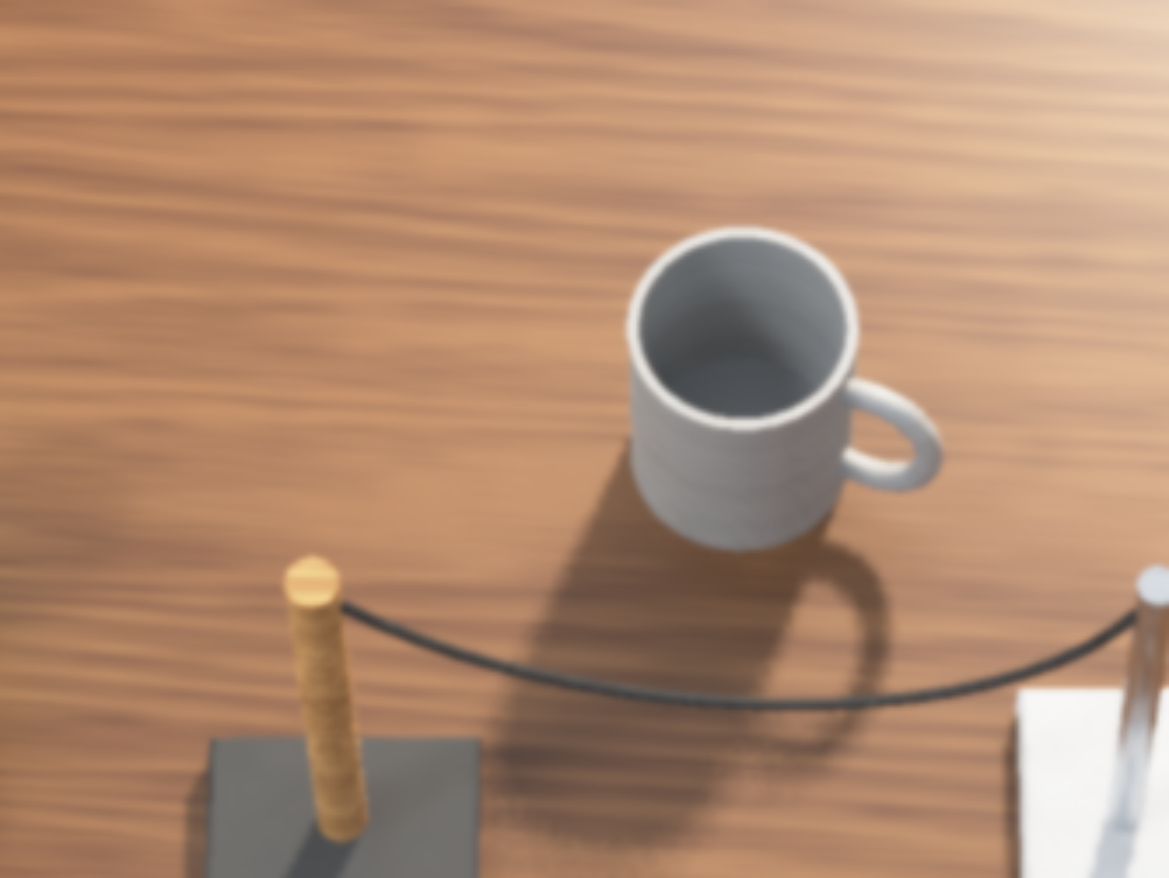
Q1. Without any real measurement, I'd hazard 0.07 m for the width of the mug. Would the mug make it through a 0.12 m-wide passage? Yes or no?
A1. Yes.

